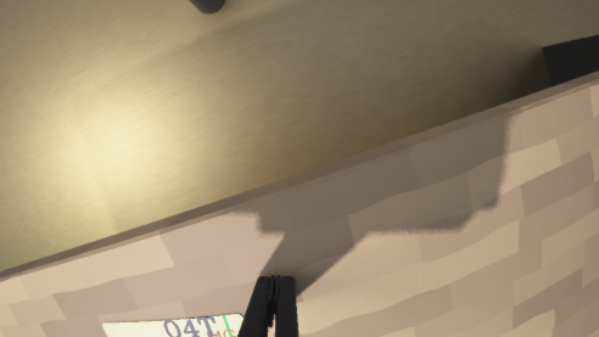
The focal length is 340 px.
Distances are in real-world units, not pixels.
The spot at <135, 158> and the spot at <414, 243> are 94cm apart.
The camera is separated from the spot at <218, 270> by 15cm.
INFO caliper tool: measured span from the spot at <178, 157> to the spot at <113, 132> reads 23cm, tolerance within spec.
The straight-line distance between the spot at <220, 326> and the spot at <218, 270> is 3cm.
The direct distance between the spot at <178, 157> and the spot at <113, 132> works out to 23cm.
